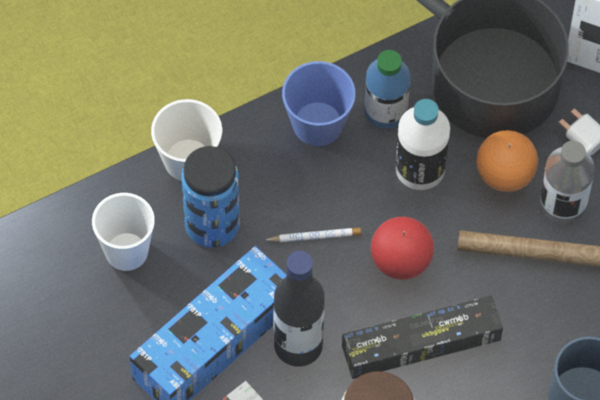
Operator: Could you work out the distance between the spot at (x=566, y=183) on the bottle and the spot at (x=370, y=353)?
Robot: 0.32 metres
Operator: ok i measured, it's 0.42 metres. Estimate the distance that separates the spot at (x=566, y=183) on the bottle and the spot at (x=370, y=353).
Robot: 0.42 metres
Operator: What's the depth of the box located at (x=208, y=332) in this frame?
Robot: 4.39 metres
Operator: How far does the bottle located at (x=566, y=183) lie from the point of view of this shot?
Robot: 4.47 metres
